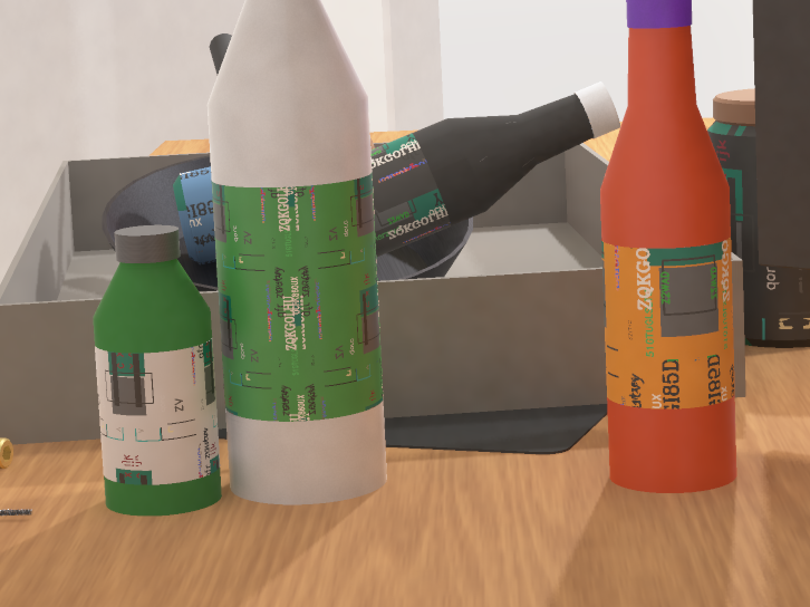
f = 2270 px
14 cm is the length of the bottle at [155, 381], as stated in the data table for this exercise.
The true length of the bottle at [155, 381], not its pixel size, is 14 cm.
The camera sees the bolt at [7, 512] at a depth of 110 cm.
